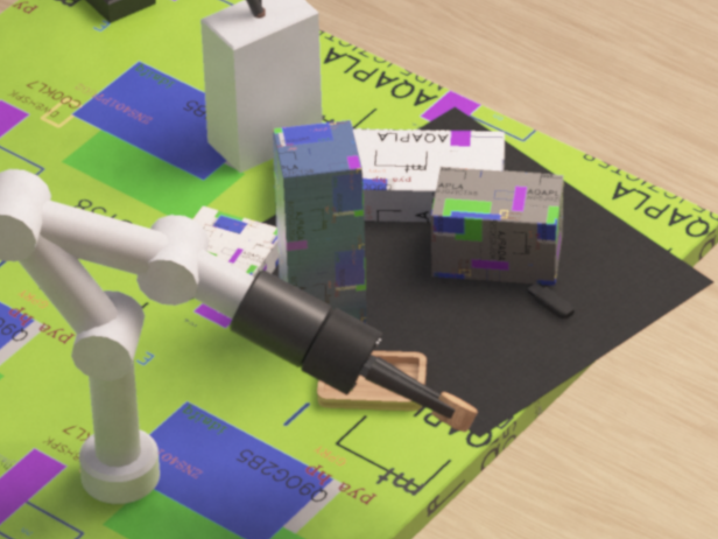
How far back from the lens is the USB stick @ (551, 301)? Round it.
3.6m

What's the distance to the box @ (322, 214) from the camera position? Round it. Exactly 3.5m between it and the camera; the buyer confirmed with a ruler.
3.5m

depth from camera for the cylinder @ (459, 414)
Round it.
3.3m

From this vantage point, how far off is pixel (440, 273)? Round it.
3.7m

